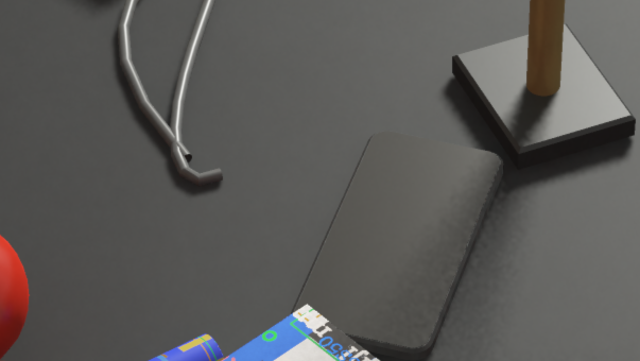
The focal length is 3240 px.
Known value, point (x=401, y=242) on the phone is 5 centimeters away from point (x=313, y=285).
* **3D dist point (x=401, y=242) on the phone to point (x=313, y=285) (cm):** 5
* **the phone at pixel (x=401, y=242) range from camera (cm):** 153
